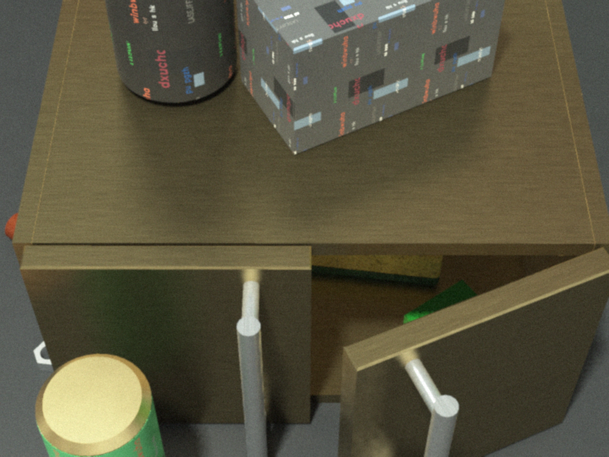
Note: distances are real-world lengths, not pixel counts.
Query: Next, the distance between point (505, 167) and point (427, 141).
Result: It comes to 4.2 cm.
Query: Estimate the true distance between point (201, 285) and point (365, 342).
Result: About 8.9 cm.
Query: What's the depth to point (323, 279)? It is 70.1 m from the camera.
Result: 70.1 m can't be right. It looks like about 70.1 cm.
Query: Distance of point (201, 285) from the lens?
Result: Point (201, 285) sits about 53.8 cm away.
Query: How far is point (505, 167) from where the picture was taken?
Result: Maybe 56.7 cm.
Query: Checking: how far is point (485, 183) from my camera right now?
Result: Approximately 56 cm.
